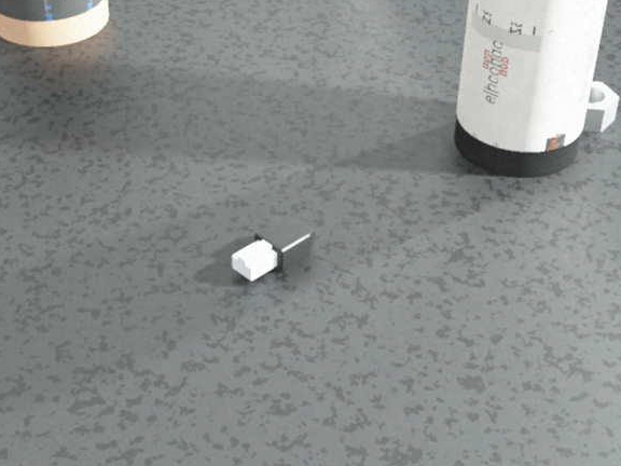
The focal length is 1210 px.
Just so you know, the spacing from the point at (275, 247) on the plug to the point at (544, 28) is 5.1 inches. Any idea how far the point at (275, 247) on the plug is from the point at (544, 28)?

5.1 inches

